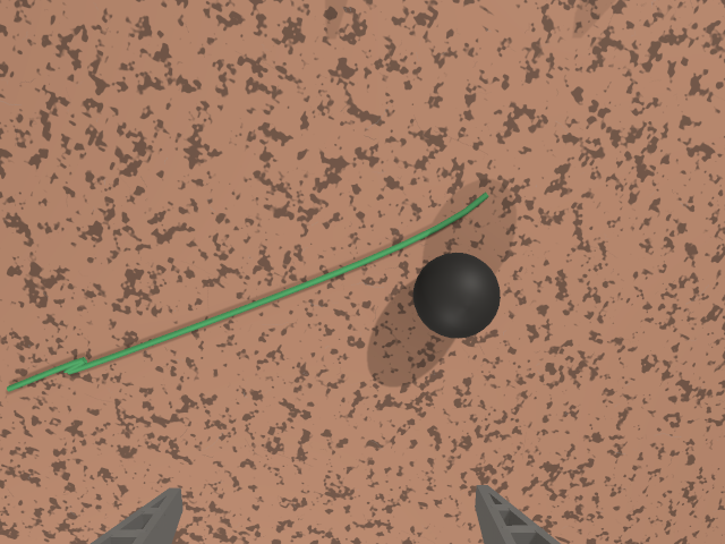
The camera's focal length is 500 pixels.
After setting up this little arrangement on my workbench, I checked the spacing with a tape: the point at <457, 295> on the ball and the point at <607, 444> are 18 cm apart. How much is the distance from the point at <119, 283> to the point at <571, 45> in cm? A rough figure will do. approximately 31 cm
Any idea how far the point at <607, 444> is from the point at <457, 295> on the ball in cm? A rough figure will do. 18 cm
